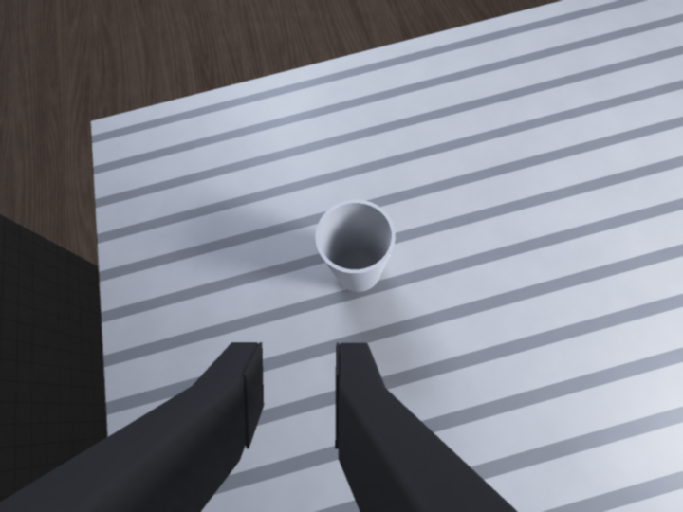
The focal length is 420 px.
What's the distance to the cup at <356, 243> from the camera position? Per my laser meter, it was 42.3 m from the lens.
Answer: It looks closer to 42.3 cm, so I'd double-check that 42.3 m.
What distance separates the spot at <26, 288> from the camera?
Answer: 67.4 cm
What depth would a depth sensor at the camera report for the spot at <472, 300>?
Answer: 41.5 cm
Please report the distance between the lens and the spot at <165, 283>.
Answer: 44.3 cm
